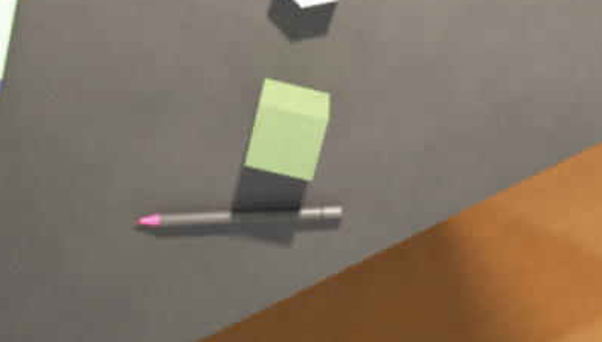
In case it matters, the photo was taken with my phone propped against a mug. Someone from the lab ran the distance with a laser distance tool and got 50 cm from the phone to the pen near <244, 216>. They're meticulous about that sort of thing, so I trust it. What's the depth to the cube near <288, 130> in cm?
44.3
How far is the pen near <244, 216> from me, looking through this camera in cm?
50
